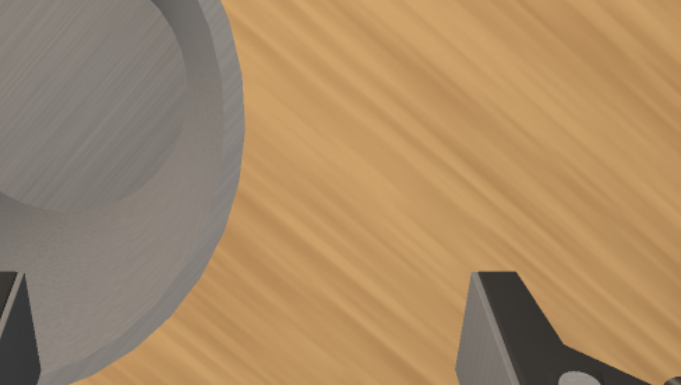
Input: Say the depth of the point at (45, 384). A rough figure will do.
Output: About 13 centimetres.
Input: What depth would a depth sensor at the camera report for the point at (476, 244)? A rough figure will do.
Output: About 21 centimetres.
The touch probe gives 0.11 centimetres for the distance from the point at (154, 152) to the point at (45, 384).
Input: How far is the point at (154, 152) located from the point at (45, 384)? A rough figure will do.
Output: About 8 centimetres, going by the photo. Is 0.11 centimetres a typo?
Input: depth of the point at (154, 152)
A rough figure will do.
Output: About 20 centimetres.
